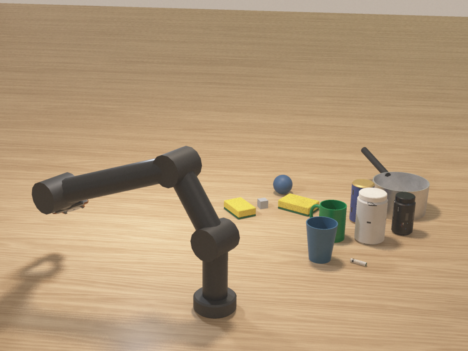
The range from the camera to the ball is 7.6 feet.
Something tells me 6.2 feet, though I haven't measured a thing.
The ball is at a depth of 7.6 feet.
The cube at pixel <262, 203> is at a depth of 7.3 feet.
